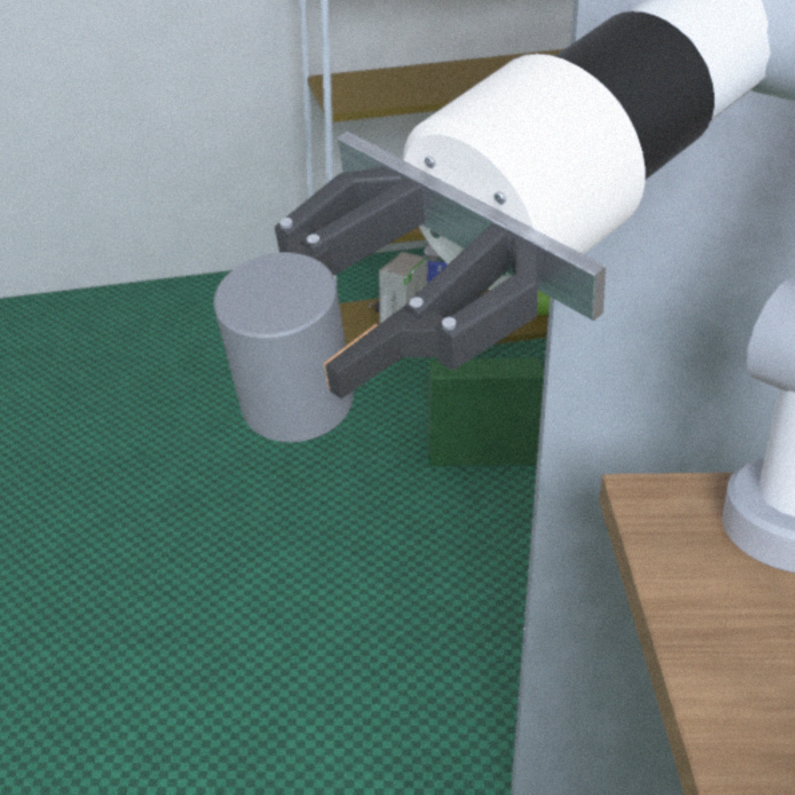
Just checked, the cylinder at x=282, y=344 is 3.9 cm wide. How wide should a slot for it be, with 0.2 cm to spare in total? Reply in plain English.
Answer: That comes to 4.1 cm.
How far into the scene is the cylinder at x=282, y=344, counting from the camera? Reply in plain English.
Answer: Depth: 38.6 cm.
